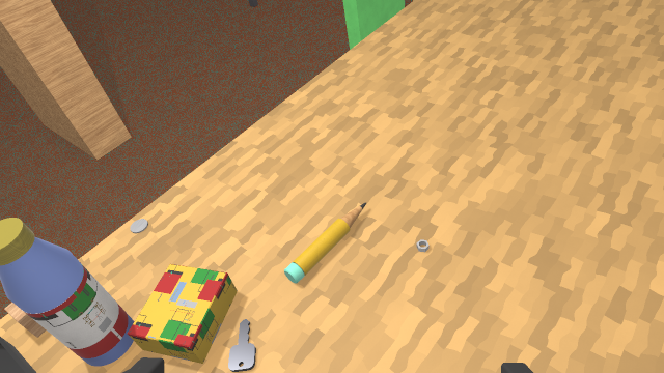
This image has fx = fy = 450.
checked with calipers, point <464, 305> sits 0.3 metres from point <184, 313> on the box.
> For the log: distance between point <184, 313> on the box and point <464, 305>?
0.3 metres.
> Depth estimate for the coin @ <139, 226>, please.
Approximately 0.645 metres.
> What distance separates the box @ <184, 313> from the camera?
Approximately 0.483 metres.
